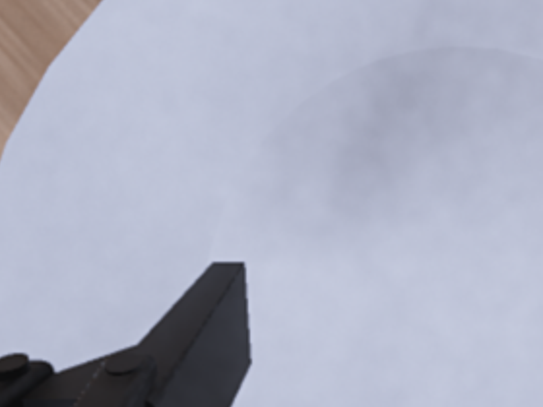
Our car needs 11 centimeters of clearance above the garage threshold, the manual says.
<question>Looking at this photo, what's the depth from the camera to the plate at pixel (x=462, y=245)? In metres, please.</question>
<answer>0.175 m</answer>
